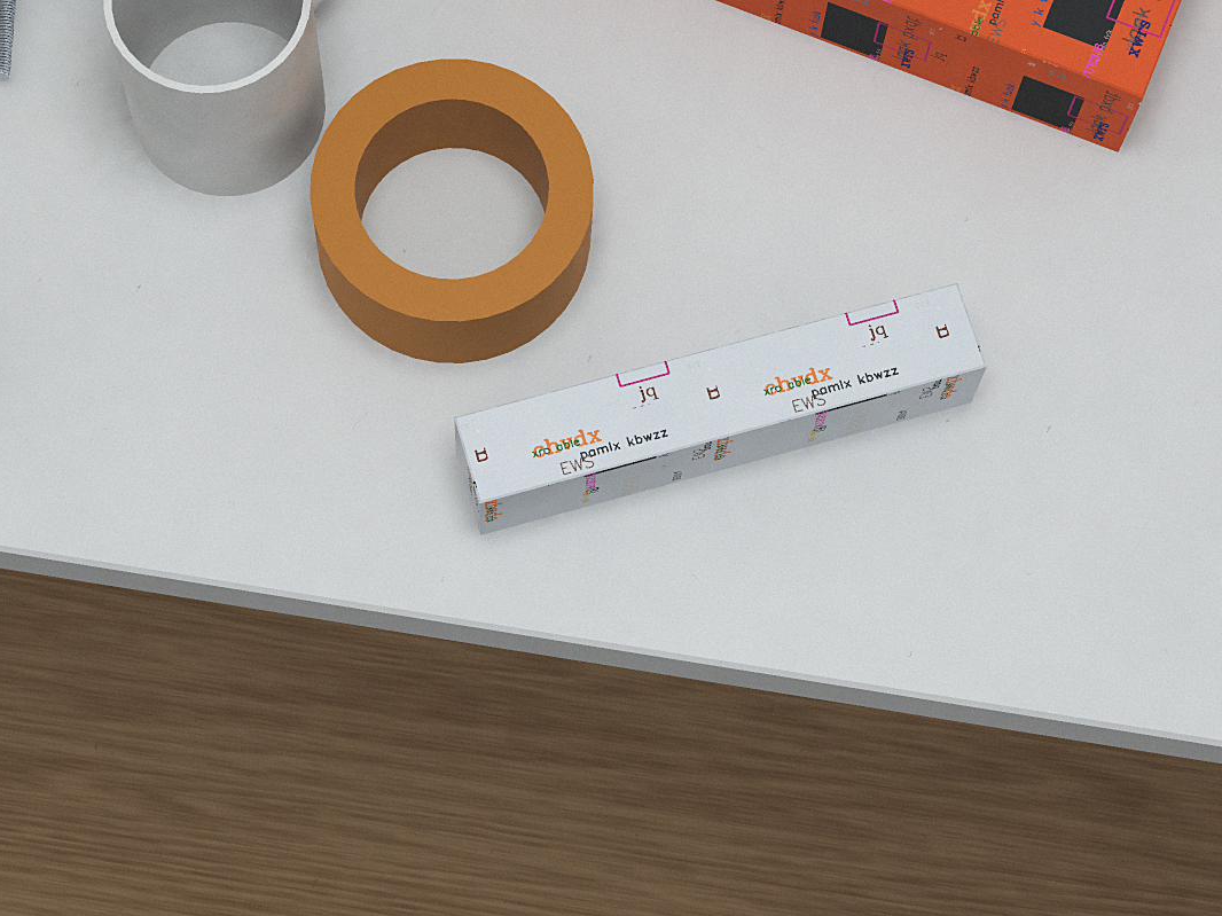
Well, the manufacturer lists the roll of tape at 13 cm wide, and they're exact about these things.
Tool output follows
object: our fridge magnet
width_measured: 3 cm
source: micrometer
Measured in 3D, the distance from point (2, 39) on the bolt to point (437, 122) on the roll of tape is 22 cm.
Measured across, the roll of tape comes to 13 cm.
